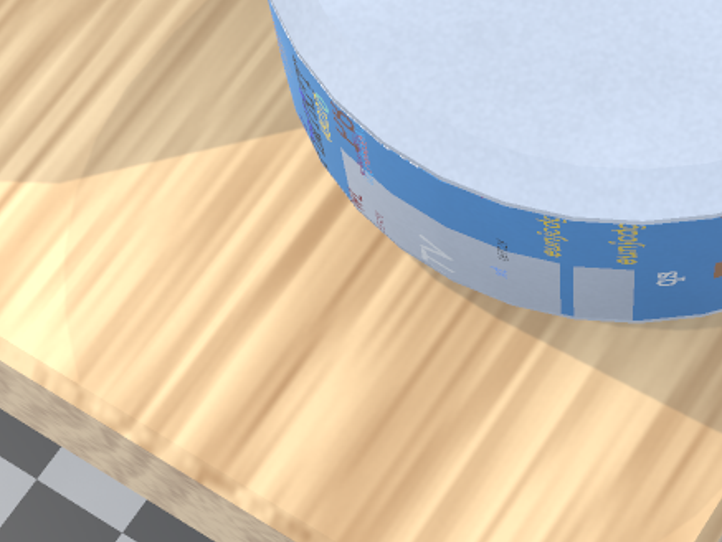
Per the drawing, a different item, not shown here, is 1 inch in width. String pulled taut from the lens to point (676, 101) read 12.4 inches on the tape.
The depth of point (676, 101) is 12.4 inches.
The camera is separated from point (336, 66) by 12.8 inches.
